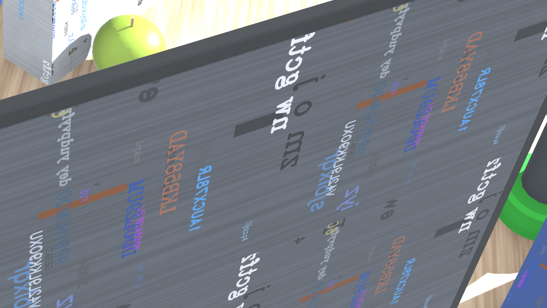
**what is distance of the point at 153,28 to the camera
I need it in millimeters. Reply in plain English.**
Relative to the camera, the point at 153,28 sits at a depth of 1150 millimeters.

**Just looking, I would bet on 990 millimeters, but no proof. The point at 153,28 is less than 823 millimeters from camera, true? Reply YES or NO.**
NO

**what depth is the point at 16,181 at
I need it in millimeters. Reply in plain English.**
The scene depth at the point at 16,181 is 554 millimeters.

